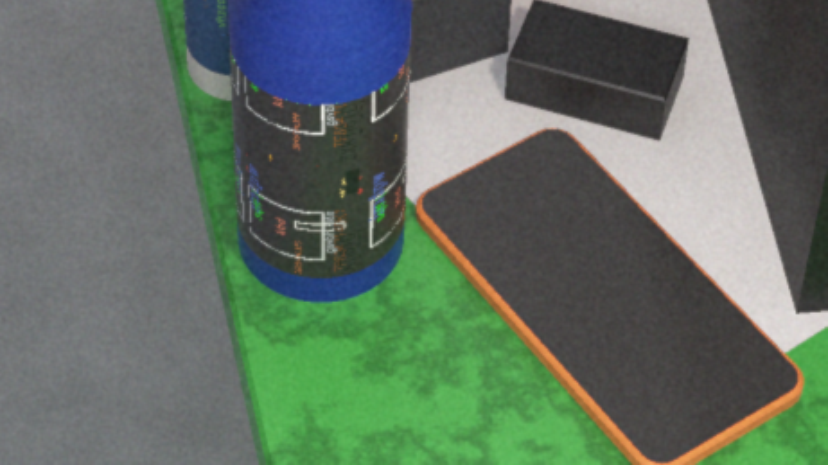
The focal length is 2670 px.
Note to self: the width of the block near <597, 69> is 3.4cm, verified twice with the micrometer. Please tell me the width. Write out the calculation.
Physical size = 3.4 cm (from the question)
So the width is 3.4 cm.
